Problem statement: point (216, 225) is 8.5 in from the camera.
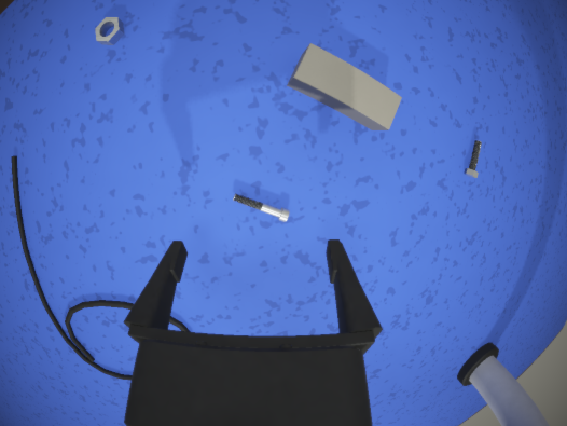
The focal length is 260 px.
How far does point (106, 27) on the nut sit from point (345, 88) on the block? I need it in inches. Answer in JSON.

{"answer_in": 8.4}

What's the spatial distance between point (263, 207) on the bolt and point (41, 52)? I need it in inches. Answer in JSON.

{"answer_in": 11}

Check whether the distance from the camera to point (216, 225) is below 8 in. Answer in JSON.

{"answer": false}

